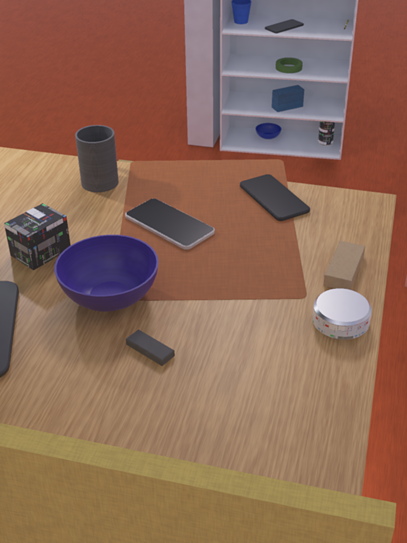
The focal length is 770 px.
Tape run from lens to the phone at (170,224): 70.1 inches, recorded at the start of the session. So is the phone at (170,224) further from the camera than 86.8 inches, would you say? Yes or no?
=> no
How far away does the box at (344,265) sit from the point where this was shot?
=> 63.6 inches
